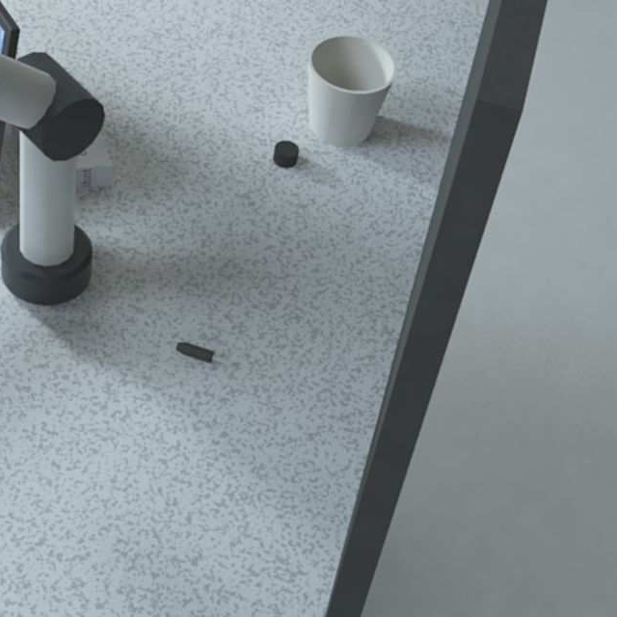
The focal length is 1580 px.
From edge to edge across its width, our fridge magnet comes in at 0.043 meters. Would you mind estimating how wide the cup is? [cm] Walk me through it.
Depth ≈ 141.2 cm
Endpoints: (308, 90), (388, 90)
Apparent span = 388 - 308 = 80 px
True span = depth · apparent span / focal length = 141.2 · 80 / 1580 = 7.1 cm
